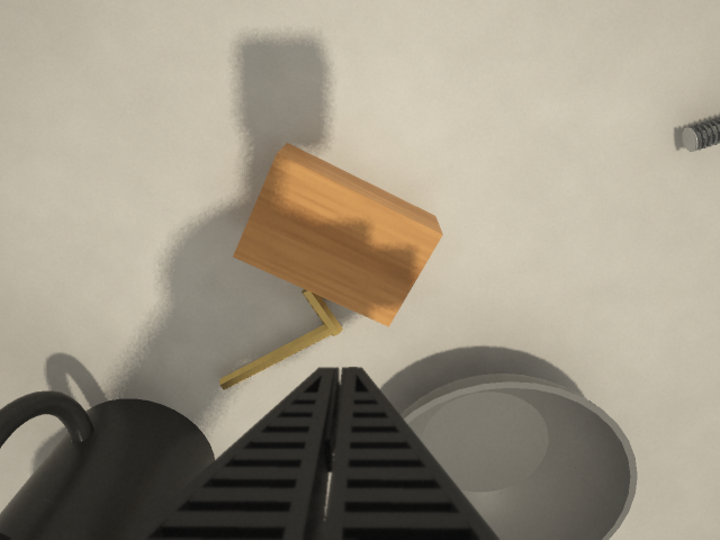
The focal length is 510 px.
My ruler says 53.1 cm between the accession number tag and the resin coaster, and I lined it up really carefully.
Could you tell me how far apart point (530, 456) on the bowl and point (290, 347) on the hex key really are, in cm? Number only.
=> 13.6
